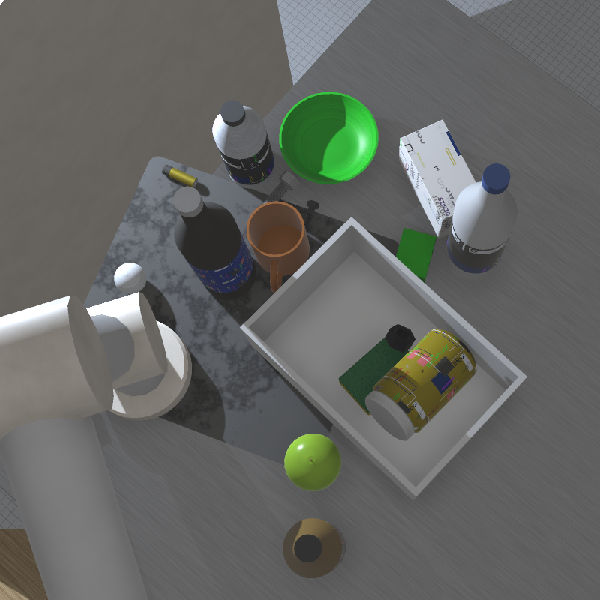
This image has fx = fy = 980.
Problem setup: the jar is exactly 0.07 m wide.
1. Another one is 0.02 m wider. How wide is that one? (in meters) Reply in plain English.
That comes to 0.09 m.
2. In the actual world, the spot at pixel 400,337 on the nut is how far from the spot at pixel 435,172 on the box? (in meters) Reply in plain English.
It comes to 0.2 m.
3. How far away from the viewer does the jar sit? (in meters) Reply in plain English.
It's 1.08 m away.
